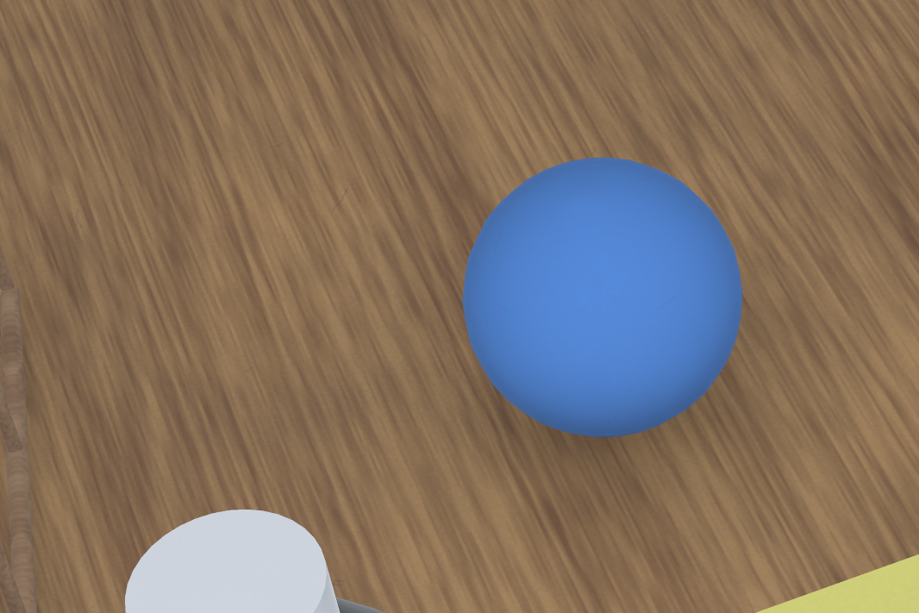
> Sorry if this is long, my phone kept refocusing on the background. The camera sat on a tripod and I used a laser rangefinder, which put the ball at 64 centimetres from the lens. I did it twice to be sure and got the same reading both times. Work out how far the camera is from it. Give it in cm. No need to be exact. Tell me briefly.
64 centimetres from the camera.
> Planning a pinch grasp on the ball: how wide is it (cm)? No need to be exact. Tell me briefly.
5 centimetres wide.
